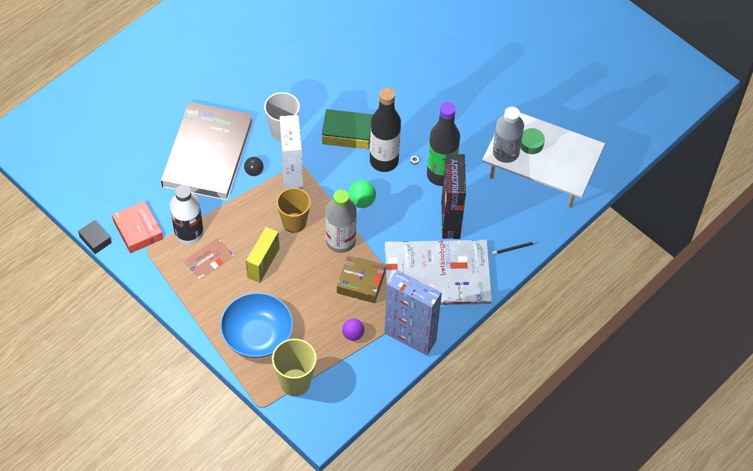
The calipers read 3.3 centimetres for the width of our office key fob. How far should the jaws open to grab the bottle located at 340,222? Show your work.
Depth ≈ 317.0 cm
Edges: (326, 221), (356, 221)
Size in the image = 356 − 326 = 30 px
Focal length ≈ 1640 px
Real size = depth × size in the image / focal length = 317.0 × 30 / 1640 = 5.8 cm
